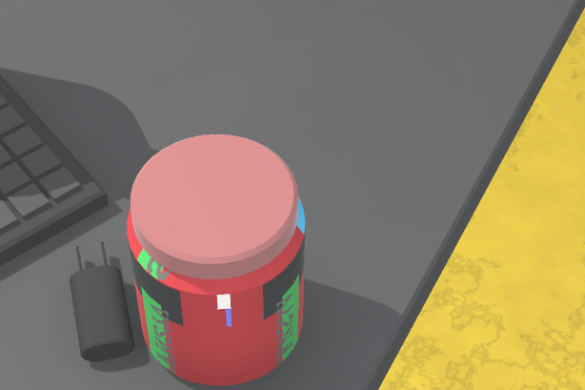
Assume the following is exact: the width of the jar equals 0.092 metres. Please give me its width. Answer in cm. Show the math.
Physical size = 9.2 cm (as stated)
No estimate is needed, so the answer is 9.2 cm.
